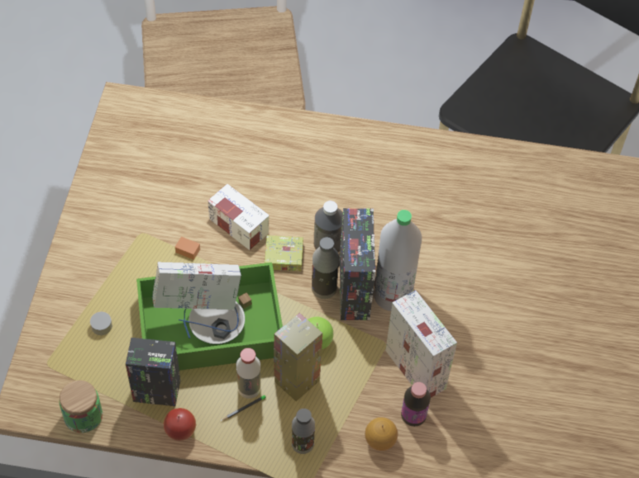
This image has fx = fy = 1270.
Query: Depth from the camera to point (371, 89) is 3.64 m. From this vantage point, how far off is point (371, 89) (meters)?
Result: 3.64 m
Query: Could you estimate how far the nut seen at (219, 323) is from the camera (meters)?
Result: 2.43 m
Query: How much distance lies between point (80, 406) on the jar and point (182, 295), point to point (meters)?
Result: 0.28 m
